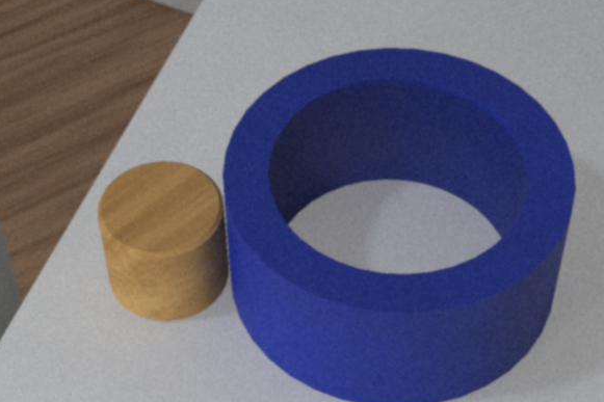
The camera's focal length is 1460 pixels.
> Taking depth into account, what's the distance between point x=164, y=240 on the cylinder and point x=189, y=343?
3.7 cm.
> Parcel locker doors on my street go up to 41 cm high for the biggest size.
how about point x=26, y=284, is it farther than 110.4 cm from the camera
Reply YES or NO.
NO.
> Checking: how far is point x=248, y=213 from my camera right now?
41.7 cm.
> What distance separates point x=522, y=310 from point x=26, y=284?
35.4 cm.
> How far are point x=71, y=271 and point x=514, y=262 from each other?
14.6 cm.
